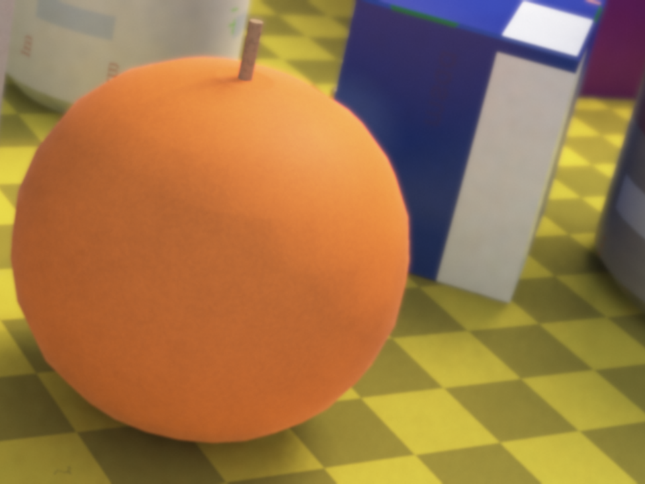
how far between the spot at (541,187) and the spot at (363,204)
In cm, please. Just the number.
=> 9.7
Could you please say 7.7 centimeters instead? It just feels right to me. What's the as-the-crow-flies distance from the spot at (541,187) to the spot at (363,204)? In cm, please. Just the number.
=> 9.7
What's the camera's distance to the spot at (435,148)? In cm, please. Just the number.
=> 34.9
